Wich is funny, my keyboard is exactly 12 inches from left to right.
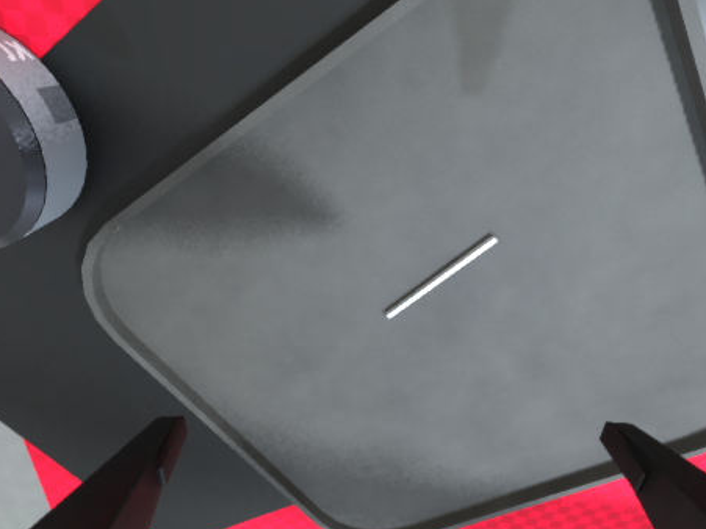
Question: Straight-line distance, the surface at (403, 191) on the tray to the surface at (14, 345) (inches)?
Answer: 9

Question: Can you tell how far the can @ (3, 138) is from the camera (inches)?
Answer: 5.8

